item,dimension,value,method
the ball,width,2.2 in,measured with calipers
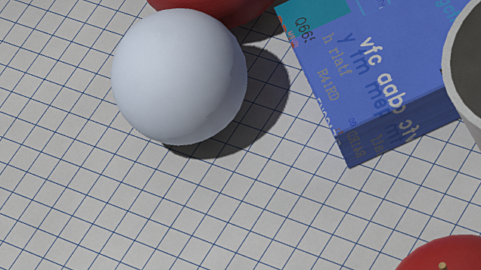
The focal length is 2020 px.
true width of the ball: 2.2 in.
